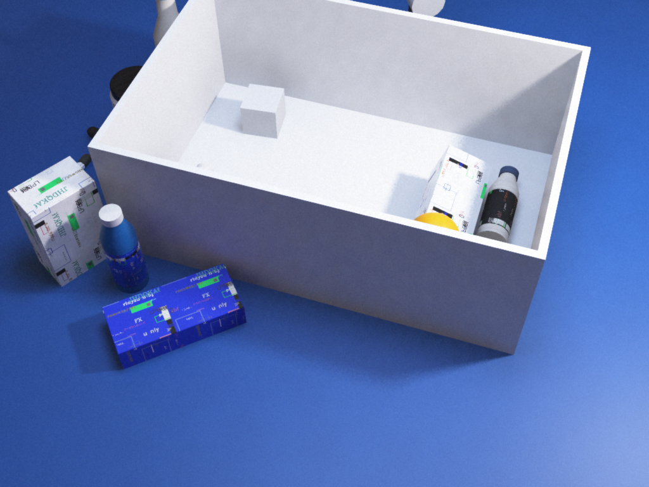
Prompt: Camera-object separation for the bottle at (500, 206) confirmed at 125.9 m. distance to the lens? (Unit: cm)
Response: Roughly 125.9 cm. The 125.9 m figure must have the wrong number or unit.

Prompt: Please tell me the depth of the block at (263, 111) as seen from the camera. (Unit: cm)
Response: 137.1 cm

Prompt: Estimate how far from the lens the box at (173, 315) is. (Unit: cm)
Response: 115.7 cm

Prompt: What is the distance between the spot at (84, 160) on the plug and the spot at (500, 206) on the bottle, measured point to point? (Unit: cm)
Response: 66.8 cm

